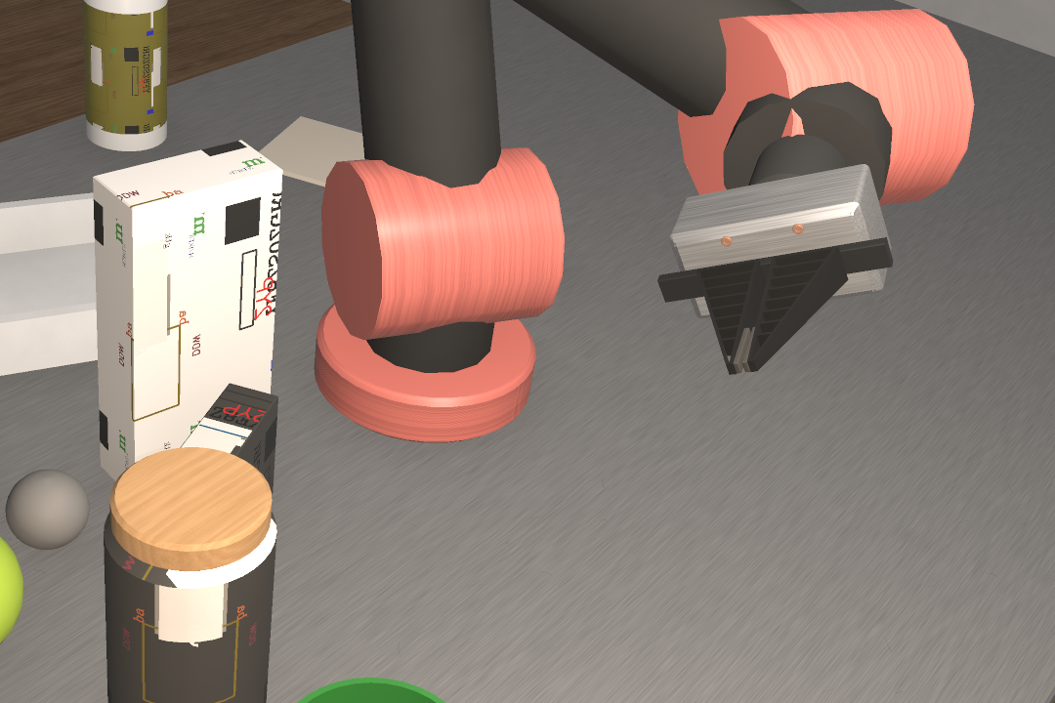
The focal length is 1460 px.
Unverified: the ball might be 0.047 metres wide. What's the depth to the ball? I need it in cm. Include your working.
Physical size ~ 4.2 cm
Edge pixels: (10, 491), (83, 527)
Size in pixels = sqrt((83 - 10)**2 + (527 - 491)**2) = 81 px
Depth = focal length * physical size / size in pixels = 1460 * 4.2 / 81 = 75.7 cm
